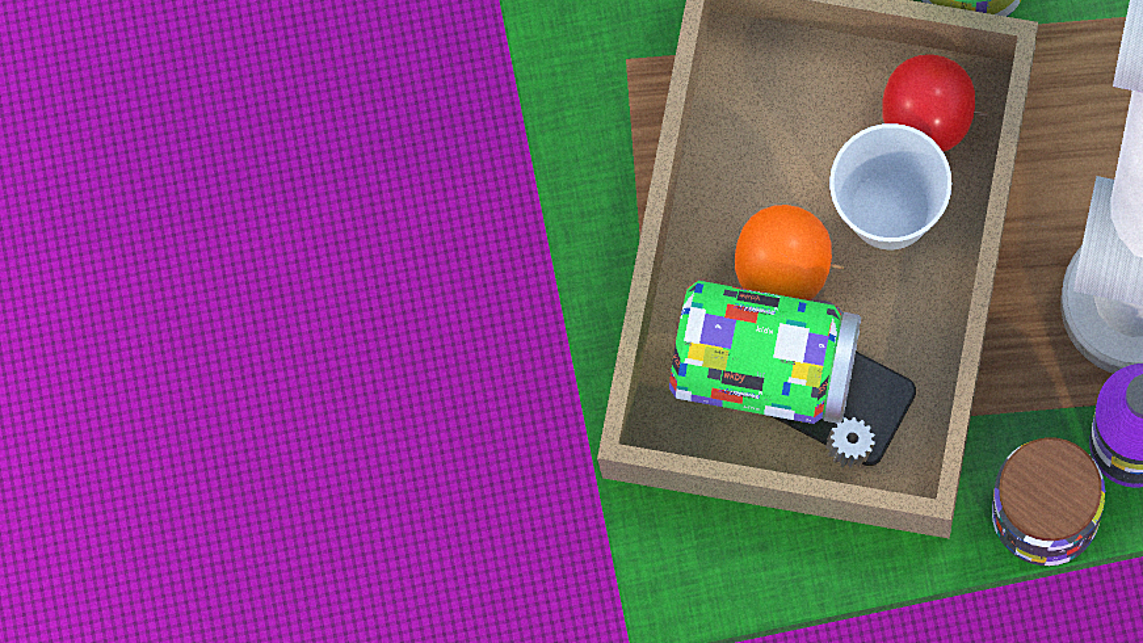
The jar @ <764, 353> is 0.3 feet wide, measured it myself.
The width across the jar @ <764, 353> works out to 0.3 feet.
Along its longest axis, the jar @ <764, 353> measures 0.4 feet.
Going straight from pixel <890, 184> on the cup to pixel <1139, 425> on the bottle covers 1.1 feet.
